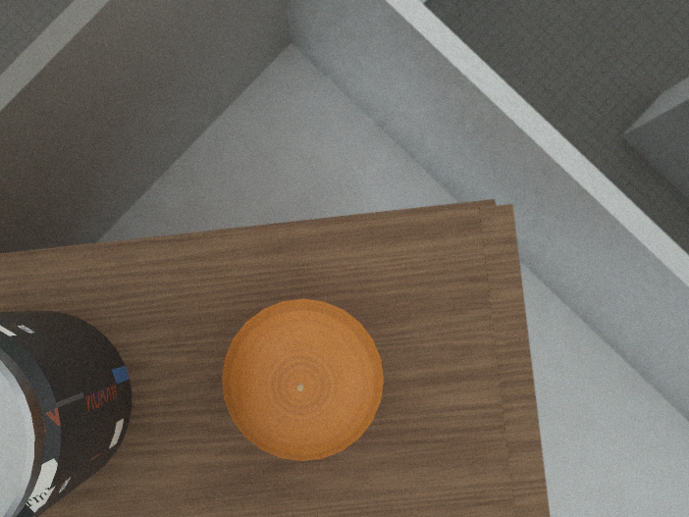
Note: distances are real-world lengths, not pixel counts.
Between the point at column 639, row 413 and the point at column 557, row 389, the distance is 11.6 cm.
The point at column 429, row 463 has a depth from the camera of 44.4 cm.
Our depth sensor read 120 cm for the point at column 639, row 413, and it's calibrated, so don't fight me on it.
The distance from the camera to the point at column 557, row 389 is 119.9 cm.
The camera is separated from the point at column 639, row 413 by 120 cm.
